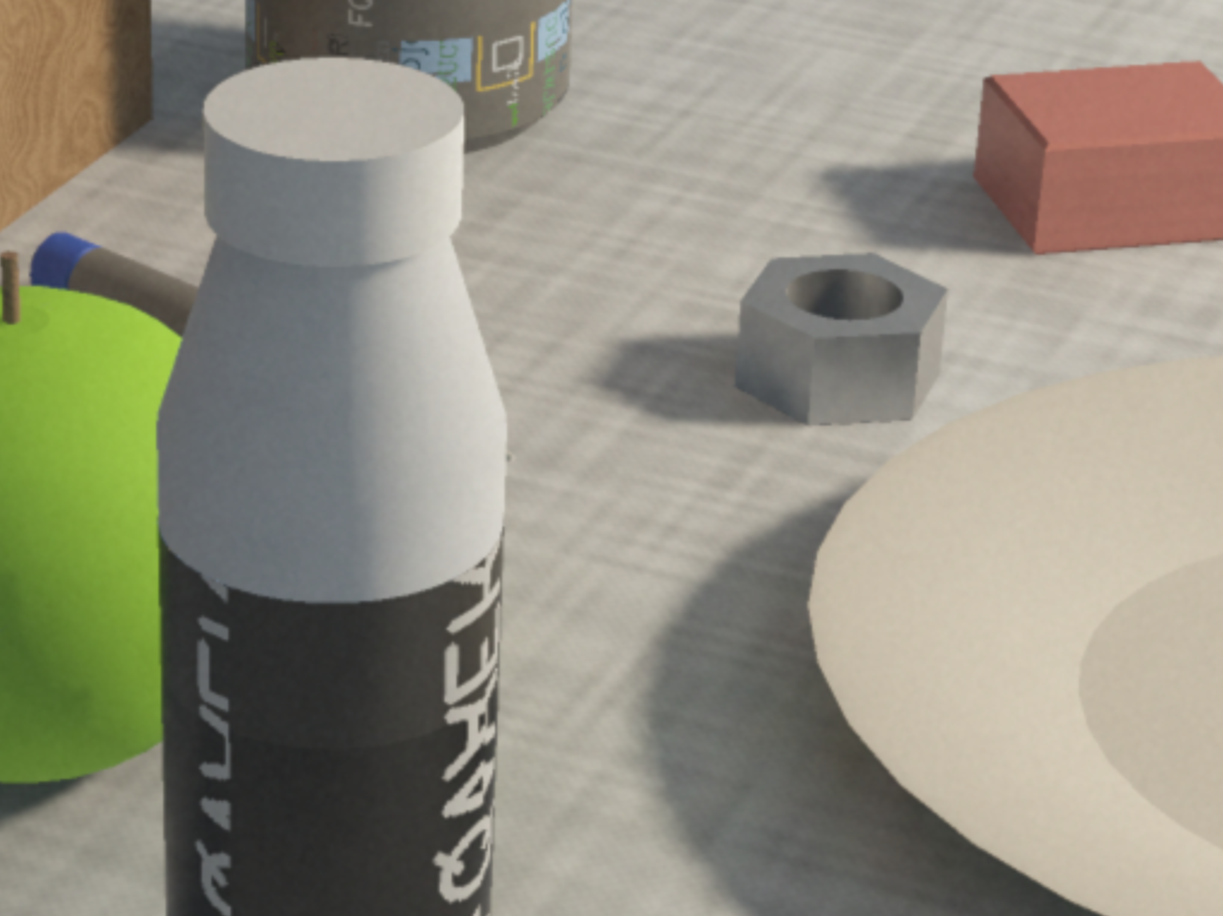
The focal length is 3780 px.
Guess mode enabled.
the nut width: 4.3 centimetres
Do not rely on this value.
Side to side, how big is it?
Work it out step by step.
Distance from the camera ≈ 65.3 cm
Edges: (738, 331), (939, 346)
Size in the image = √((939 − 738)² + (346 − 331)²) = 202 px
Physical size = distance from the camera × size in the image / focal length = 65.3 × 202 / 3780 = 3.5 cm
